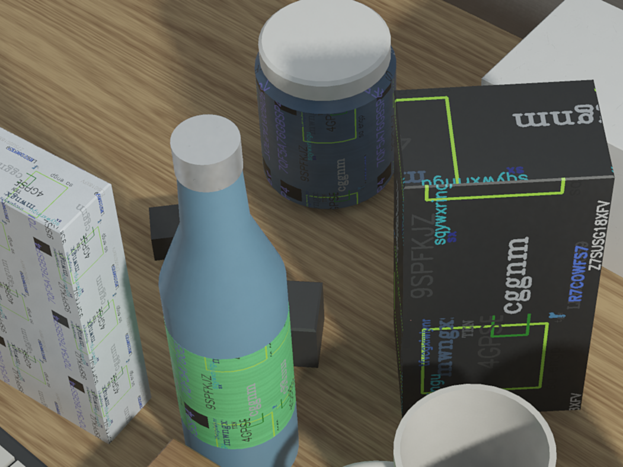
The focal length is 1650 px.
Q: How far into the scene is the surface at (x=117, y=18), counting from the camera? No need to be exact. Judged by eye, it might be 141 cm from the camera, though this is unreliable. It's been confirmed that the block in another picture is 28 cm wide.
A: 110 cm.
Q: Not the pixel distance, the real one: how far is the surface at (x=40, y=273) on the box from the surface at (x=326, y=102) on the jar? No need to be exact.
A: 21 cm.
